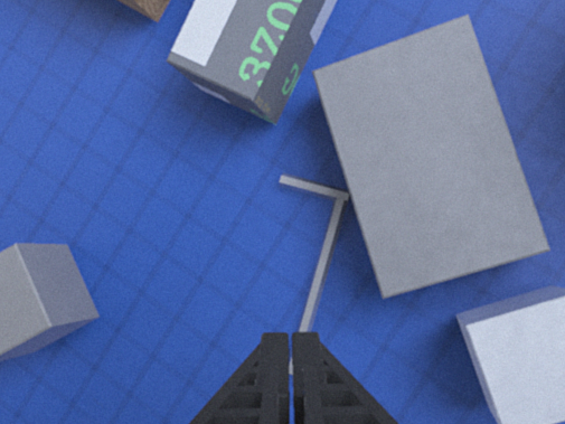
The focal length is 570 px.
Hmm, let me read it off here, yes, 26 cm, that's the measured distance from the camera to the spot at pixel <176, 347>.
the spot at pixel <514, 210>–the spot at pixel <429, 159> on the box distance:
4 cm
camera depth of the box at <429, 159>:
21 cm
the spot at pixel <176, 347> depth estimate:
26 cm
